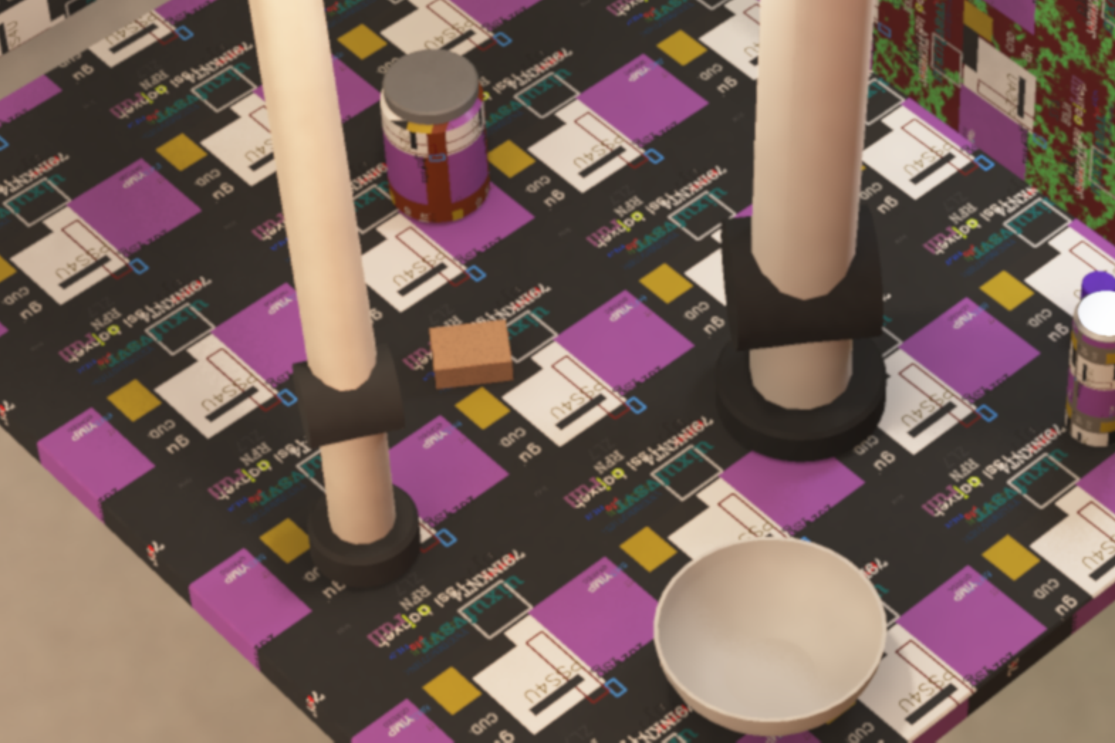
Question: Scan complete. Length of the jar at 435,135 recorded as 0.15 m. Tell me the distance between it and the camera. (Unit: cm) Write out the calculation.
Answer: True size = 15.0 cm (from the question)
Edges: (428, 50), (441, 221)
Size in the image = √((441 − 428)² + (221 − 50)²) = 171 px
Focal length ≈ 3970 px
Distance from the camera = focal length × true size / size in the image = 3970 × 15.0 / 171 = 348.2 cm
